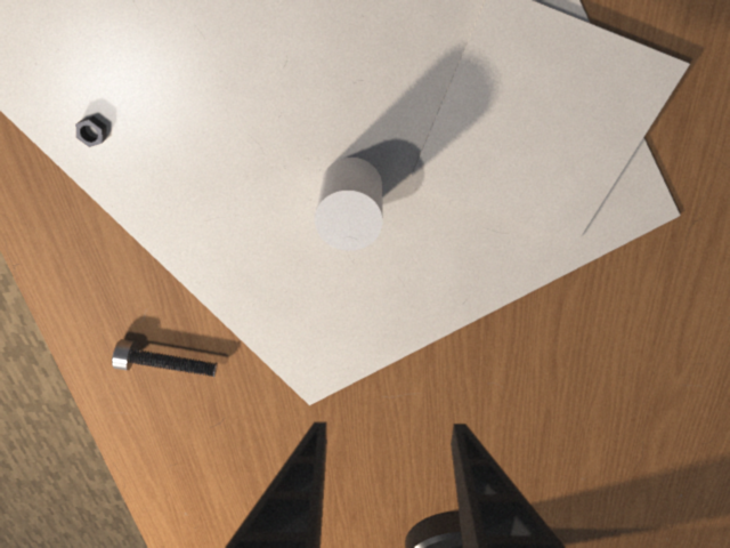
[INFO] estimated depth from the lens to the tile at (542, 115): 29 centimetres
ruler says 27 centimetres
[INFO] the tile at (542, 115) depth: 27 centimetres
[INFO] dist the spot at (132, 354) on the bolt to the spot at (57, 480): 136.7 centimetres
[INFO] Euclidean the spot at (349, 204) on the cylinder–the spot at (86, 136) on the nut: 13.3 centimetres
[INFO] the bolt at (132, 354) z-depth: 34.6 centimetres
